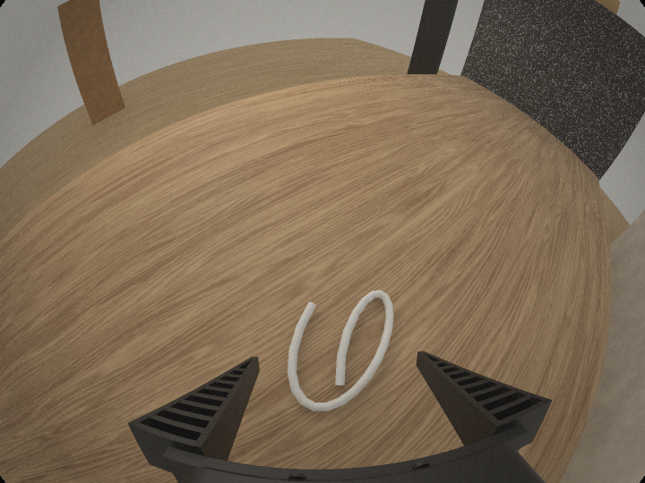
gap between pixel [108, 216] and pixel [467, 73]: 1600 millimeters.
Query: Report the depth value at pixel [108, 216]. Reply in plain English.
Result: The depth is 277 millimeters.
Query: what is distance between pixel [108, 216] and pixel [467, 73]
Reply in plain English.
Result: It's 1600 millimeters, as stated.
